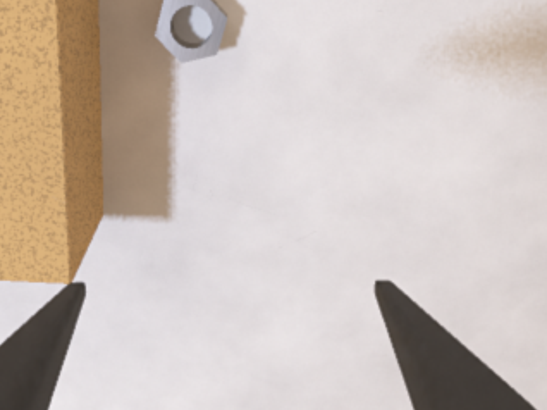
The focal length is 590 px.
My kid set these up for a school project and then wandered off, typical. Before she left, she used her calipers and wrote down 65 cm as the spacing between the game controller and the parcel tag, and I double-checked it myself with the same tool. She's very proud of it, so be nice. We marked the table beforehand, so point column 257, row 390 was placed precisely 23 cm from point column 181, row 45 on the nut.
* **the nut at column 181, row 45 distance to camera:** 28.4 cm
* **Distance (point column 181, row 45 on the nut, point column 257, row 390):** 23 cm
